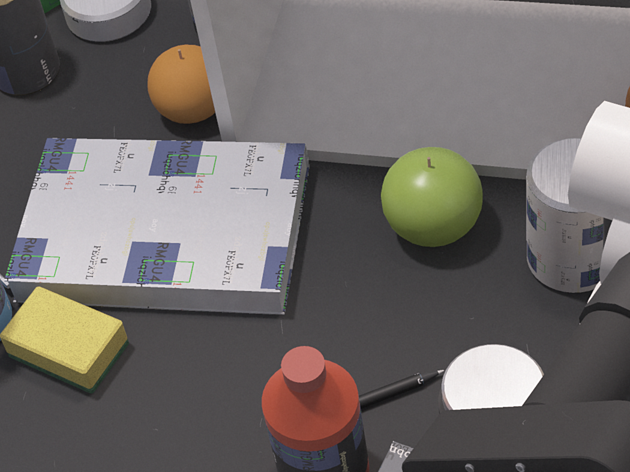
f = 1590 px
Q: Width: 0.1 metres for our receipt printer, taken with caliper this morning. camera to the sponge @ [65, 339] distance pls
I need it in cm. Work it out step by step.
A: Physical size: about 6.3 cm
Edge pixels: (48, 374), (80, 304)
Size in the image = sqrt((80 - 48)^2 + (374 - 304)^2) = 77 px
Distance from the camera = focal length * physical size / size in the image = 1590 * 6.3 / 77 = 130.1 cm
